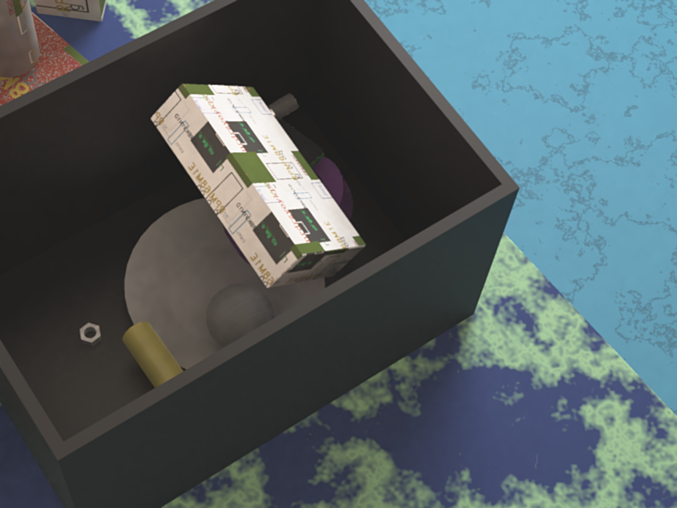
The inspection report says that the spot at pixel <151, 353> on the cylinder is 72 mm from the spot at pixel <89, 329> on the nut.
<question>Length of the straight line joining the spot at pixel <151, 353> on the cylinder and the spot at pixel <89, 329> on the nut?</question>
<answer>72 mm</answer>
